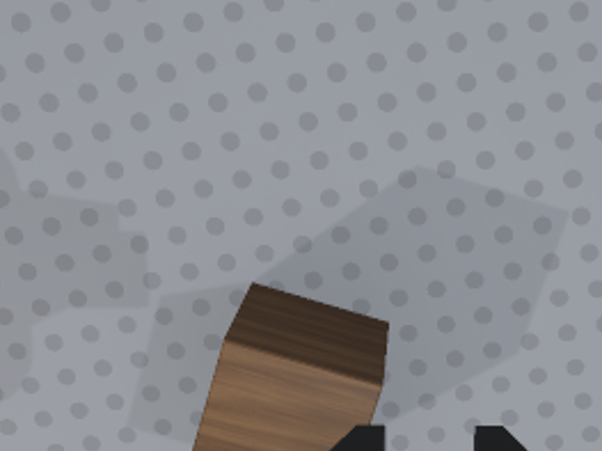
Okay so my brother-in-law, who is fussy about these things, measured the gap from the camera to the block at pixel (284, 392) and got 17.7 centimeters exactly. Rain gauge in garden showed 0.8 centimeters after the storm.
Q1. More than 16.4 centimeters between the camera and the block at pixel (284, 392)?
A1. yes

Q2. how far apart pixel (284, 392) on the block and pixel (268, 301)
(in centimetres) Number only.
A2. 2.4

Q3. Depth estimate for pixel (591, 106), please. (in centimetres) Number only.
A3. 18.4

